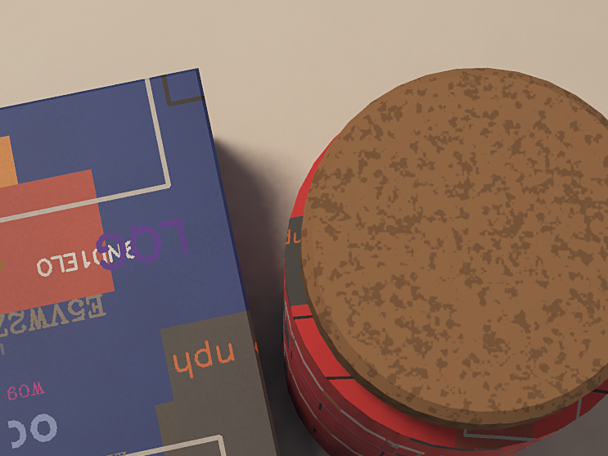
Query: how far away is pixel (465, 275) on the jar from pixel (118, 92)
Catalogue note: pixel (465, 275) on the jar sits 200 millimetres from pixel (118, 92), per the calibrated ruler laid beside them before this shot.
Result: 200 millimetres
